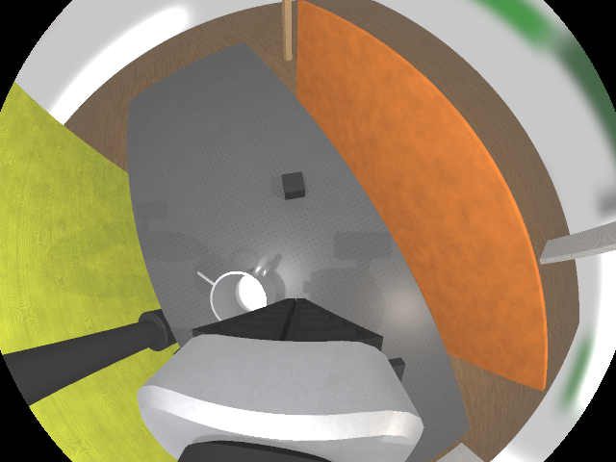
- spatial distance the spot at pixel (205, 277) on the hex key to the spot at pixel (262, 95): 46.5 cm
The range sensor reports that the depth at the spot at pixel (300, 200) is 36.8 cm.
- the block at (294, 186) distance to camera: 33.5 cm
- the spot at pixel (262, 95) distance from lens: 42.1 cm
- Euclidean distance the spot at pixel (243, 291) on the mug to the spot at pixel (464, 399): 207.8 cm
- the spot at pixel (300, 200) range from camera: 36.8 cm
